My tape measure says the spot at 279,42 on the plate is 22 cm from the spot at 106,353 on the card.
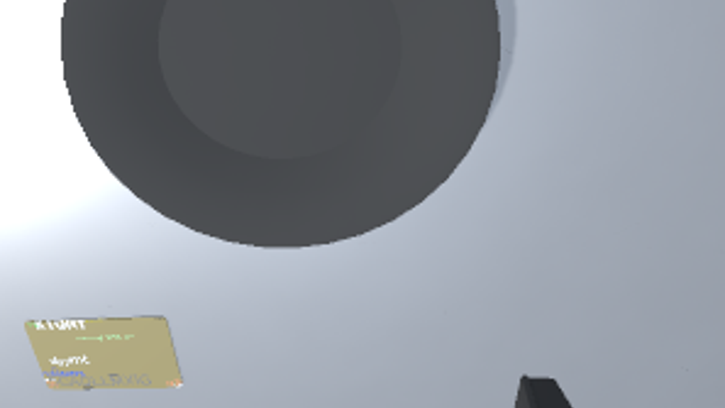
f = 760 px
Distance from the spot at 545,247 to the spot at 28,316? 29.9 cm
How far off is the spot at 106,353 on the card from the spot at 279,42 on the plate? 22 cm
